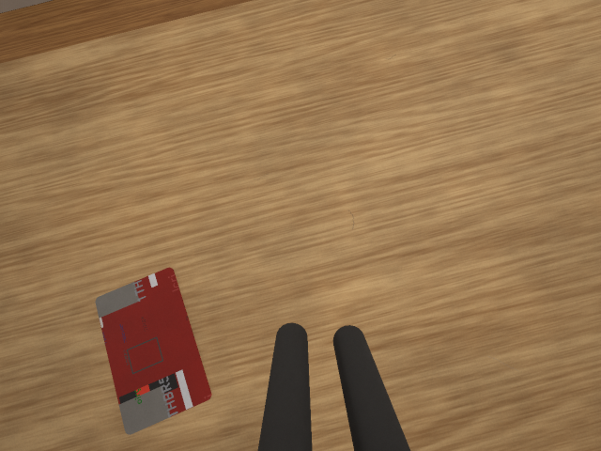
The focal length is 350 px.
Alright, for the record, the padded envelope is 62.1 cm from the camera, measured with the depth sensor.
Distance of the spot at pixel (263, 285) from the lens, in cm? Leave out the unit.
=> 22.3
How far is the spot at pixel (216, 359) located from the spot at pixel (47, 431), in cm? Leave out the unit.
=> 10.8
